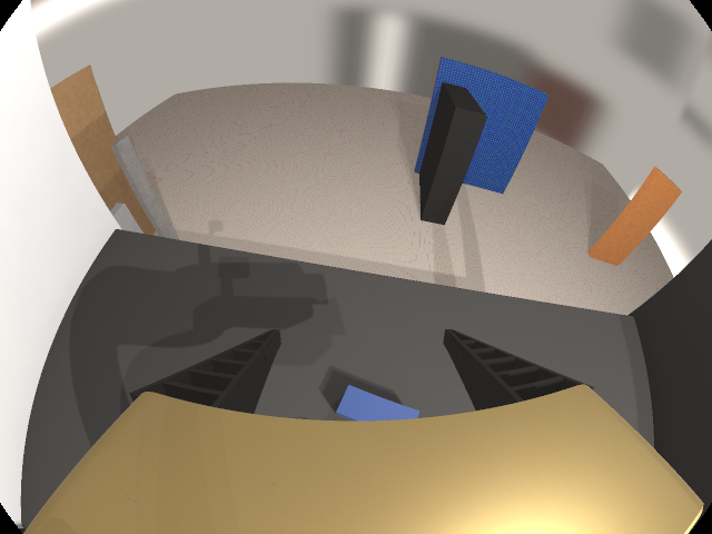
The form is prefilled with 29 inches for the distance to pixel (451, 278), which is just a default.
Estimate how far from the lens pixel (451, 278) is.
60 inches.
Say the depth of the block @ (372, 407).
9 inches.
